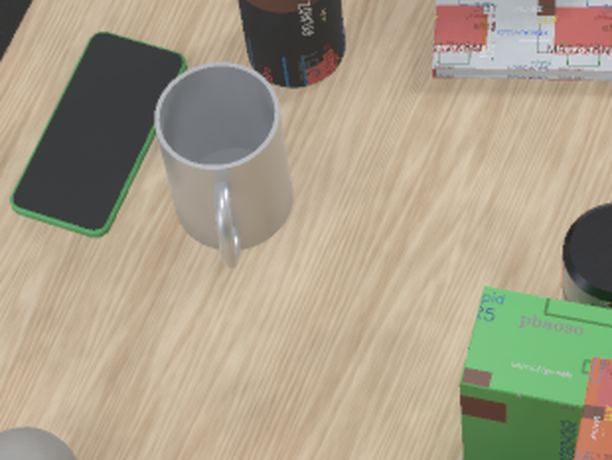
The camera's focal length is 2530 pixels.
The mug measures 8 cm across.
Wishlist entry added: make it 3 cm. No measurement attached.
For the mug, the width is 8 cm.
